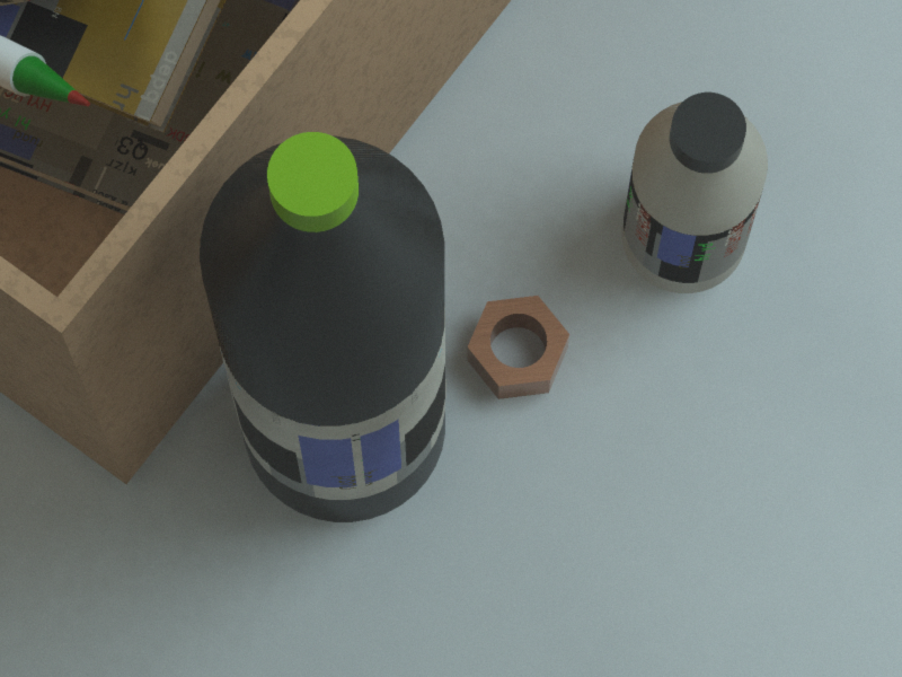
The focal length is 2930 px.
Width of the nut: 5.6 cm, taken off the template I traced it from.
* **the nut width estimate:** 5.6 cm.
